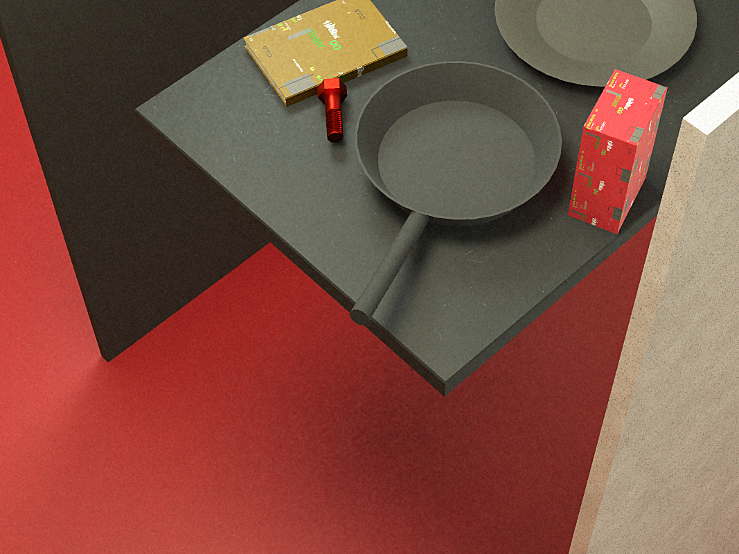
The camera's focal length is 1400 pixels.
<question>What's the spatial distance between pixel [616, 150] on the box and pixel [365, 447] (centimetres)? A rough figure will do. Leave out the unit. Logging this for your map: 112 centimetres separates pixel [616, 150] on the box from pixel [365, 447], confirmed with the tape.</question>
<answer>112</answer>
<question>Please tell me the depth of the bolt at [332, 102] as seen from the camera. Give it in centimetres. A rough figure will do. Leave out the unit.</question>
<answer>169</answer>
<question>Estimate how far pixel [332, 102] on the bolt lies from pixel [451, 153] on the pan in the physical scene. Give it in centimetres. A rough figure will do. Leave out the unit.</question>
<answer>16</answer>
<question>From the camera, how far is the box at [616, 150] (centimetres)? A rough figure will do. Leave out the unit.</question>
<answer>149</answer>
